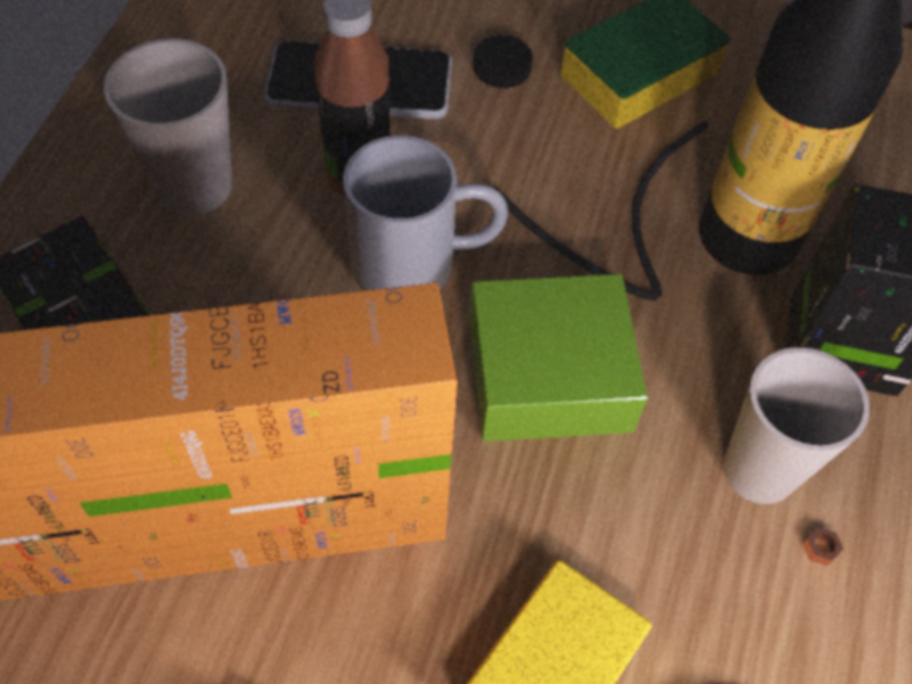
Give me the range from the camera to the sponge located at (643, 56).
0.815 meters

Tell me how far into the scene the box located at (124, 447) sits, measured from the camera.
0.486 meters

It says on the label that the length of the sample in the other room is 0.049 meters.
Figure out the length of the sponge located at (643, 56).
0.119 meters

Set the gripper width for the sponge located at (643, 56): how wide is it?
0.08 meters

